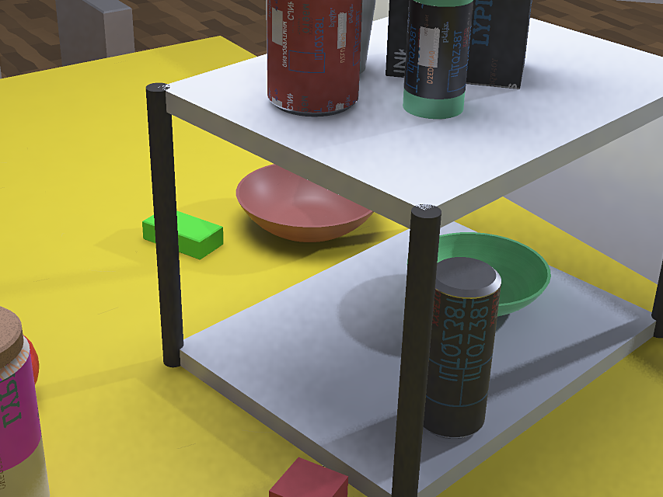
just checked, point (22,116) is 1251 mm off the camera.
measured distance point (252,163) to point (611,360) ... 465 mm.
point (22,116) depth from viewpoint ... 1251 mm.
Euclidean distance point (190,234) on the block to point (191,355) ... 179 mm.
